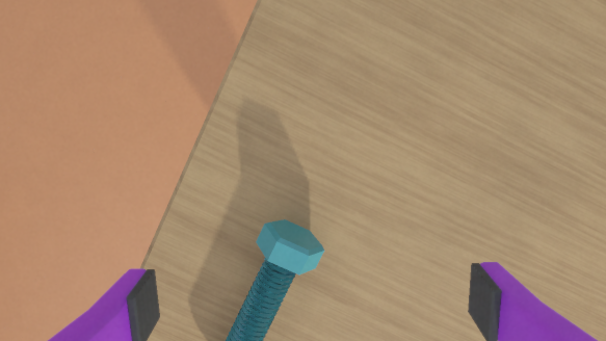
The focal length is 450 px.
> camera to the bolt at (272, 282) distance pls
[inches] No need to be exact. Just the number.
8
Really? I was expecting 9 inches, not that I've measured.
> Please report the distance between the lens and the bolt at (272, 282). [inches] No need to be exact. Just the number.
8
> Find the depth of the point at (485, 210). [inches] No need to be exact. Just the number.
8
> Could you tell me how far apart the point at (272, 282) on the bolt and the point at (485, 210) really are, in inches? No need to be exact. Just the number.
4
